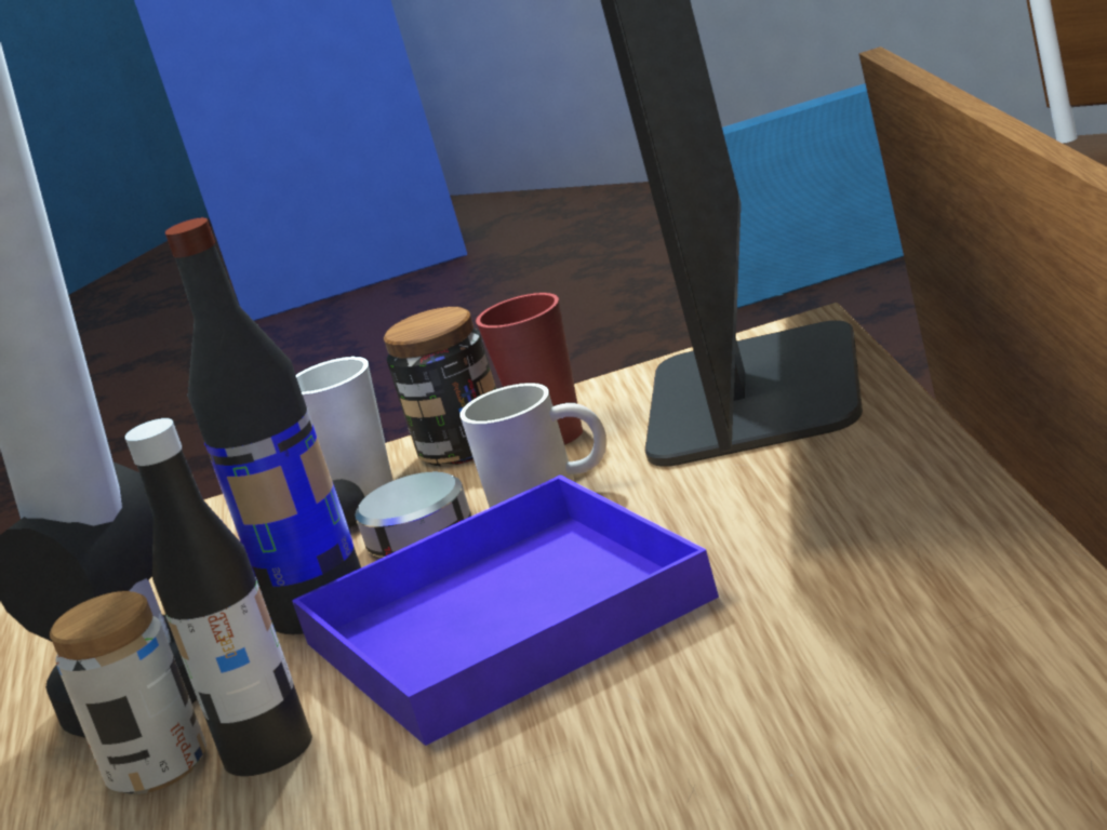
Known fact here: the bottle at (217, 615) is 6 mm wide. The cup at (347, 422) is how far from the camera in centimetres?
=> Roughly 167 cm
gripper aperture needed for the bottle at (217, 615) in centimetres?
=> About 6 cm, going by the photo. Is 6 mm a typo?
